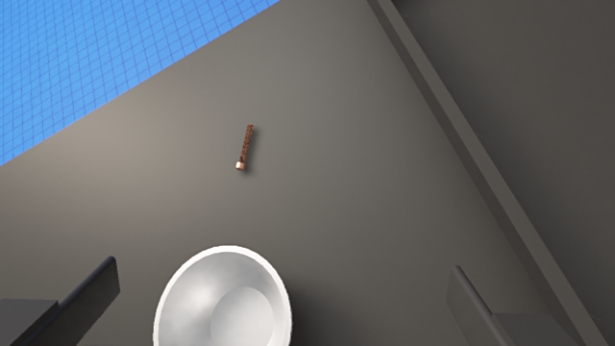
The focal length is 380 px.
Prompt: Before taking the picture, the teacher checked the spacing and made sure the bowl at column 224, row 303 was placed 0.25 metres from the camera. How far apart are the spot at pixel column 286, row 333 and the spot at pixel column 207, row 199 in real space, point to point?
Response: 0.125 metres

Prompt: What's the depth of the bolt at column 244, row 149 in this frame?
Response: 0.287 metres

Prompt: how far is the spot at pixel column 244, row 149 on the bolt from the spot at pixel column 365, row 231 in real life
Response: 0.11 metres

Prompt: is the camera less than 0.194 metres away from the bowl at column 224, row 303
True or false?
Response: False

